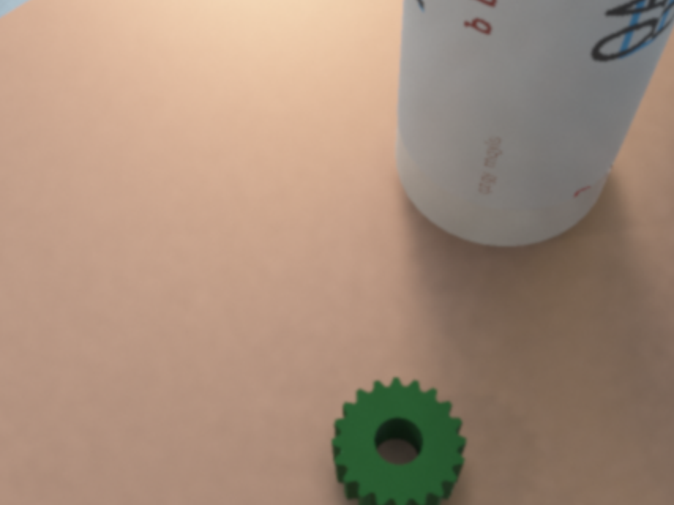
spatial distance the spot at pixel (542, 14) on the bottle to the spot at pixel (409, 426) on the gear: 74 mm.
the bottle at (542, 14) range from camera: 134 mm.
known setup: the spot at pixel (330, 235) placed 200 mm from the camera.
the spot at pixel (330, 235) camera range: 200 mm.
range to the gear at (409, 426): 171 mm.
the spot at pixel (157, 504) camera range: 176 mm.
